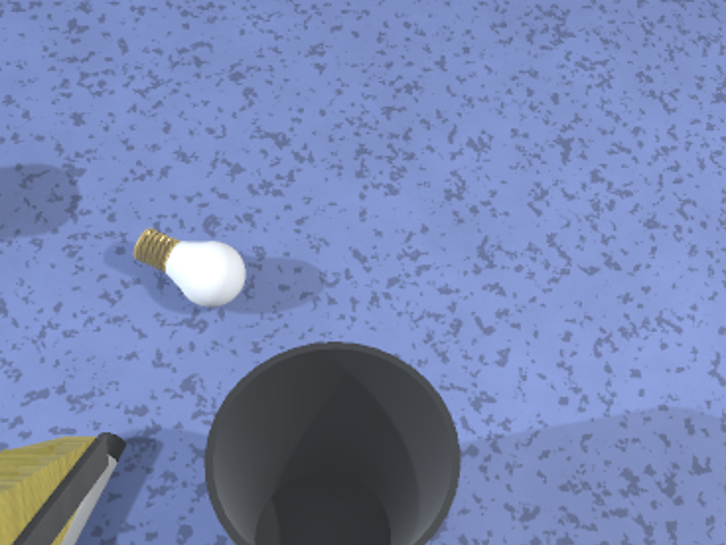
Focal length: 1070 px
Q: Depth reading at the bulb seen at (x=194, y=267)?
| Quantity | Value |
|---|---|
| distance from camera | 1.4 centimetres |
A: I think there's been a mix-up: it looks like 50.2 centimetres, not 1.4 centimetres.
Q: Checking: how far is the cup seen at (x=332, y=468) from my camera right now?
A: About 48 centimetres.
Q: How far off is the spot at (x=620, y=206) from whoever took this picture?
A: About 57.4 centimetres.
